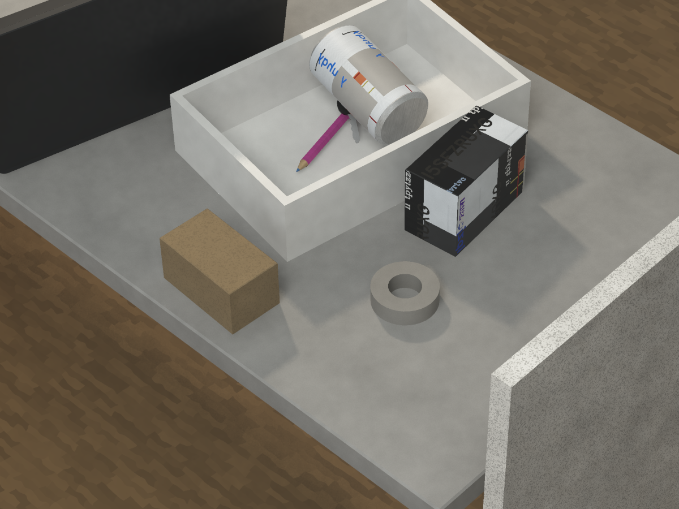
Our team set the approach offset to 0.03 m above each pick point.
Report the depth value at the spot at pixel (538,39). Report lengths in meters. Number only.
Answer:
3.6
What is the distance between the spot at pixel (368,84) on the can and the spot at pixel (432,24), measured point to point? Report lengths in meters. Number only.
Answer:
0.15
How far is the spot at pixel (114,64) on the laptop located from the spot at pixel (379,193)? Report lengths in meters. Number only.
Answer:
0.29
